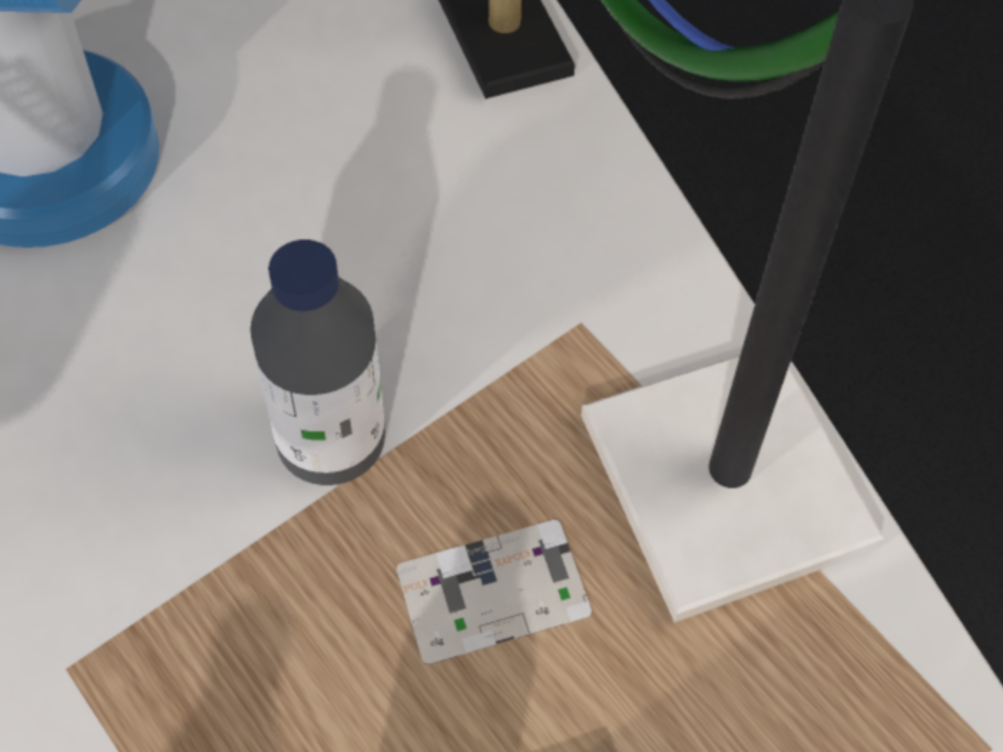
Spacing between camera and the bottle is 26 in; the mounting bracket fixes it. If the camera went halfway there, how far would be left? 13 in
